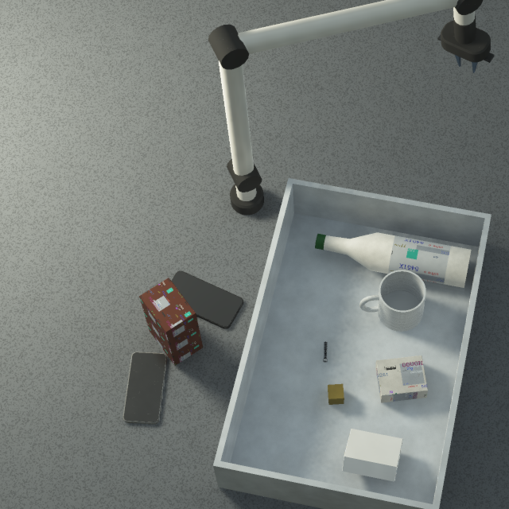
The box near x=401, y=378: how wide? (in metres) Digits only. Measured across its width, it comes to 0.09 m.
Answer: 0.09
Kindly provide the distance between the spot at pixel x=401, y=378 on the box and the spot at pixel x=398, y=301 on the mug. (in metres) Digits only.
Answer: 0.18
